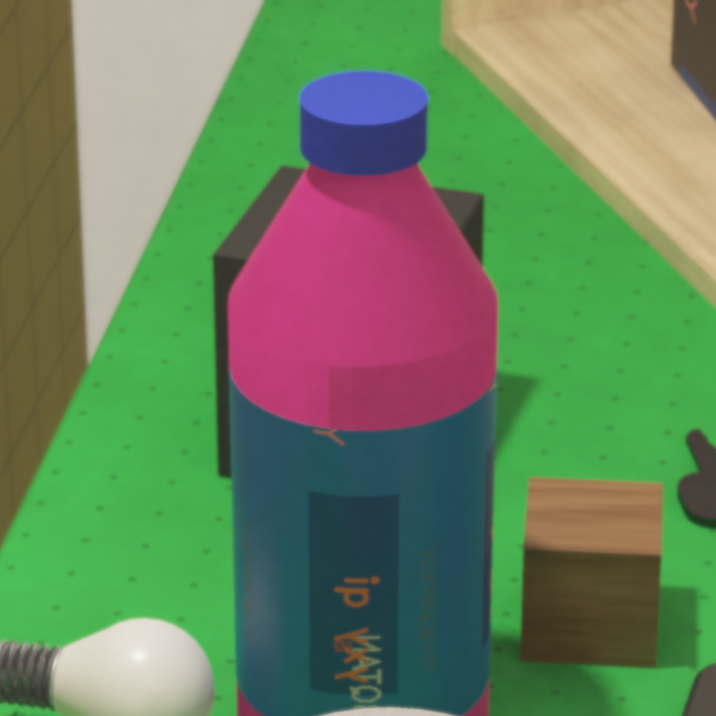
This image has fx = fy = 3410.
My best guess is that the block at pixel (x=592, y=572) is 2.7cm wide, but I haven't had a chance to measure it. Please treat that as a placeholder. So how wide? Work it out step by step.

Depth ≈ 88.8 cm
Edges: (522, 569), (660, 575)
Apparent span = √((660 − 522)² + (575 − 569)²) = 138 px
Real span = depth × apparent span ÷ focal length = 88.8 × 138 ÷ 3410 = 3.6 cm
